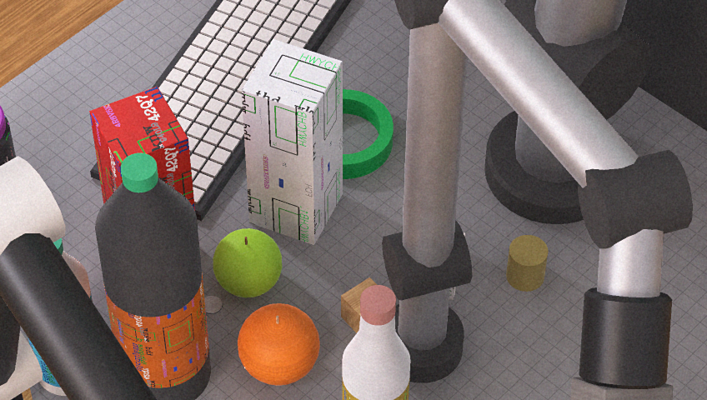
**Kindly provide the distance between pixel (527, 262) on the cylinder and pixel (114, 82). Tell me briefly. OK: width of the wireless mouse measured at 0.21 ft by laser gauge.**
roughly 1.7 ft

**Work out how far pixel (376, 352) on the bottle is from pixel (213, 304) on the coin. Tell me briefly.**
Estimated: 1 ft.

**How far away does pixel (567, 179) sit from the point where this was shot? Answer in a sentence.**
It's 6.4 ft away.

